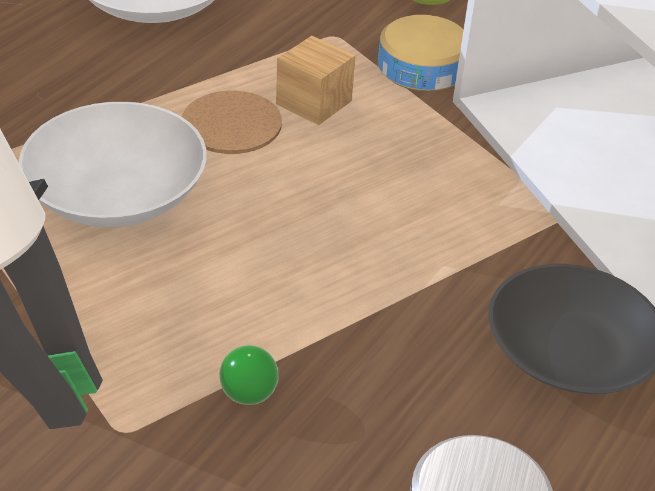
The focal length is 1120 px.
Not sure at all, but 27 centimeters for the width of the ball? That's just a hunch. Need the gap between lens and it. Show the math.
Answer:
True size ≈ 3.9 cm
Endpoints: (219, 375), (278, 375)
Size in pixels = 278 − 219 = 59 px
Distance = focal length × true size / size in pixels = 1120 × 3.9 / 59 = 74.0 cm
